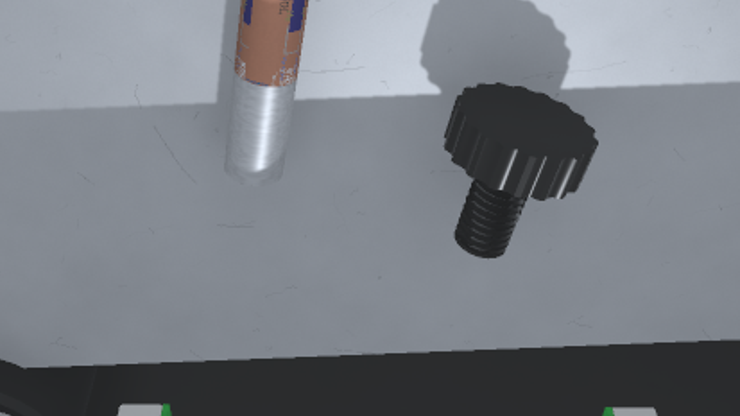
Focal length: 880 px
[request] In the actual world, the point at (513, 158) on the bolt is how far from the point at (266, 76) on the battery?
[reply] about 82 mm
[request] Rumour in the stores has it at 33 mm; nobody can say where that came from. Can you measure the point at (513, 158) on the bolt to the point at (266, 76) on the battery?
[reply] about 82 mm
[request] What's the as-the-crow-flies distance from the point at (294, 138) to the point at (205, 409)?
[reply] about 223 mm
